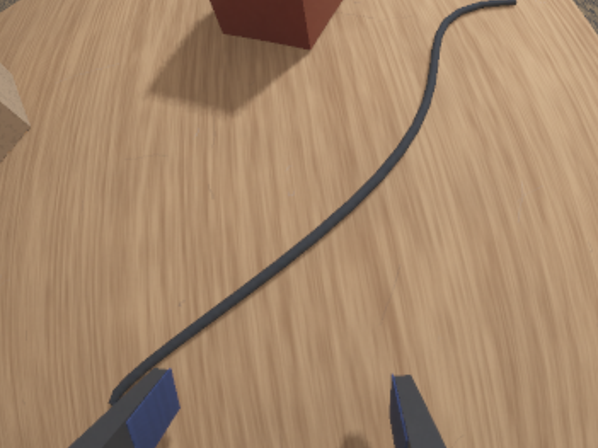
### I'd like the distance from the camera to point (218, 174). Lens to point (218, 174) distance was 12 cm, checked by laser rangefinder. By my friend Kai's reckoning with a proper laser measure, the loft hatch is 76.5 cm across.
12 cm

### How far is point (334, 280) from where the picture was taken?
10.4 cm

